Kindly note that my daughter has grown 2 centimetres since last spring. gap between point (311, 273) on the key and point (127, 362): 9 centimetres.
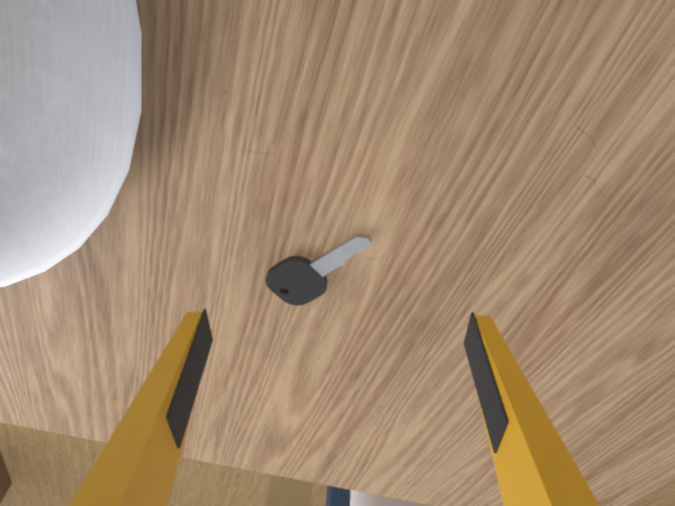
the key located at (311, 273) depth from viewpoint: 14 centimetres
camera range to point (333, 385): 18 centimetres
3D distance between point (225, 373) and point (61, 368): 7 centimetres
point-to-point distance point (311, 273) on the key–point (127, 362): 9 centimetres
